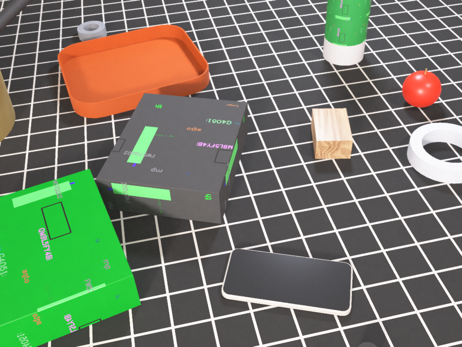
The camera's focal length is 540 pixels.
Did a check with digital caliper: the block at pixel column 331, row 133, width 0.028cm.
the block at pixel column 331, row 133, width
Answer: I think there's been a mix-up: it looks like 5.7cm, not 0.028cm.
